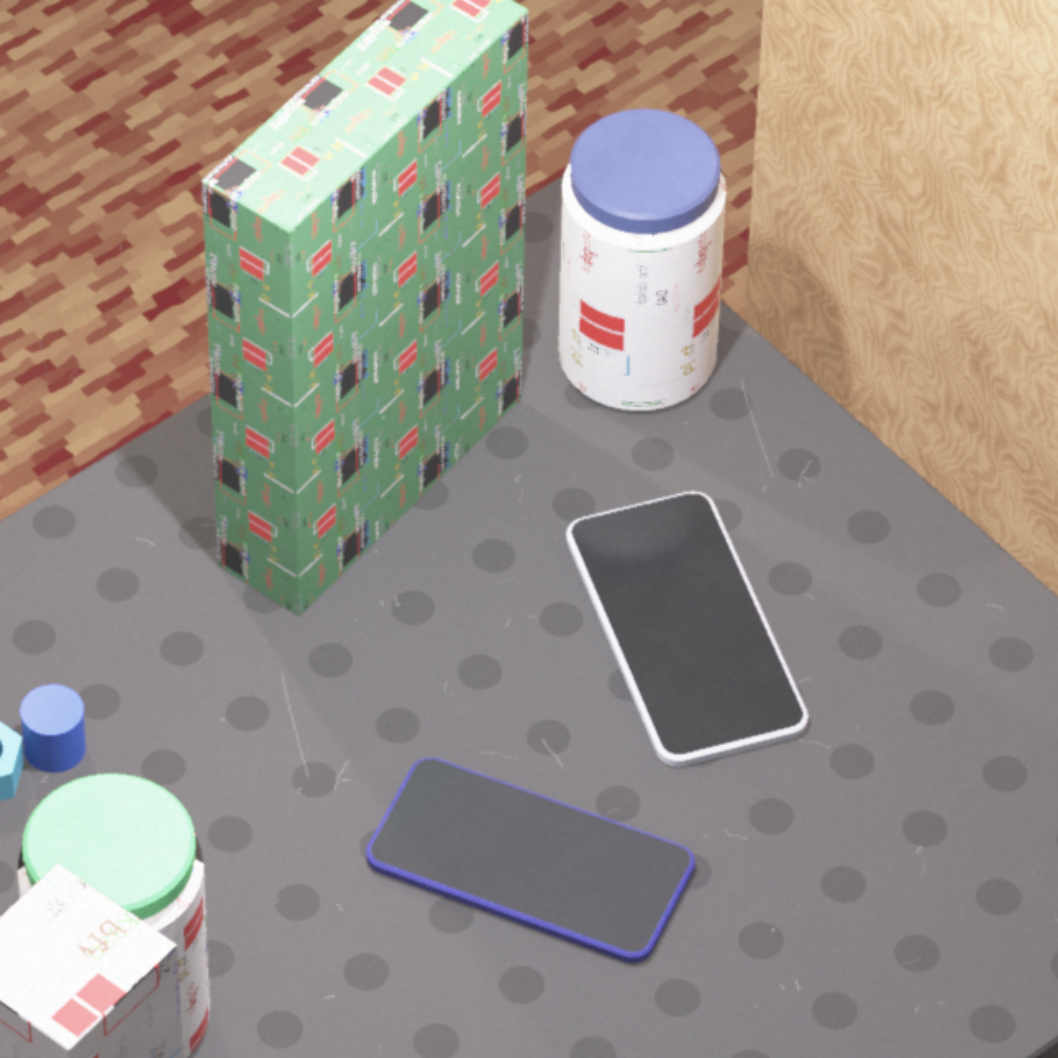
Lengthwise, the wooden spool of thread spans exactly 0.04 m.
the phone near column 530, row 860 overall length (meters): 0.15
